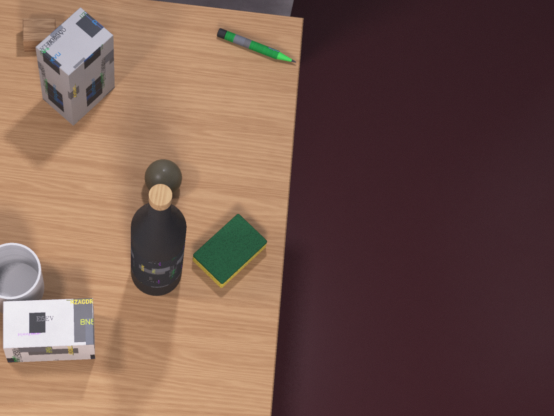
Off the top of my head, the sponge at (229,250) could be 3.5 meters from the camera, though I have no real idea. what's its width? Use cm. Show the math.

Distance from the camera ≈ 195.7 cm
Opposite edges: (214, 234), (244, 266)
Apparent span = sqrt((244 - 214)^2 + (266 - 234)^2) = 44 px
Focal length ≈ 1310 px
Real span = distance from the camera * apparent span / focal length = 195.7 * 44 / 1310 = 6.6 cm
